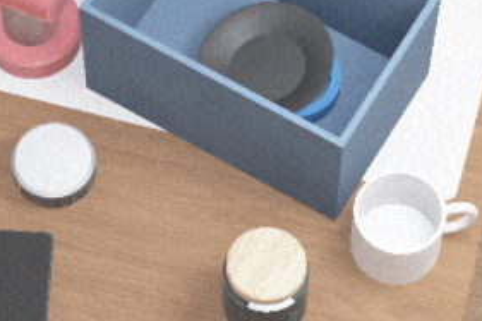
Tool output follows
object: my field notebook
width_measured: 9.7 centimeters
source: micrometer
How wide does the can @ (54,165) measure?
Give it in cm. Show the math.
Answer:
Distance ≈ 256.9 cm
Endpoints: (12, 165), (95, 165)
Span in the image = 95 - 12 = 83 px
Focal length ≈ 2530 px
Physical span = distance * span in the image / focal length = 256.9 * 83 / 2530 = 8.4 cm
